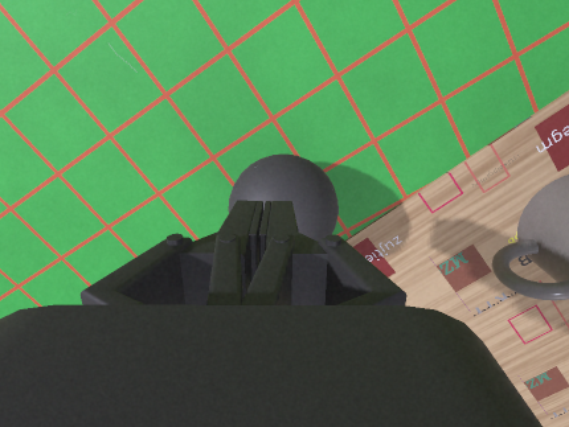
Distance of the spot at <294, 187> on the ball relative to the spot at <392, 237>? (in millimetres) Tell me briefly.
It's about 108 millimeters.
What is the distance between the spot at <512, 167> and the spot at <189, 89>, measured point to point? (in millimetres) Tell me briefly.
220 millimeters
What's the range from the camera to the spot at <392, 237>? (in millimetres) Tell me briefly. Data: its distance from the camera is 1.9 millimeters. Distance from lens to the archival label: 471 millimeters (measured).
I think there's been a mix-up: it looks like 251 millimeters, not 1.9 millimeters.
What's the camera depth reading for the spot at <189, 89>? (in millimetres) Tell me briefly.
Roughly 215 millimeters.
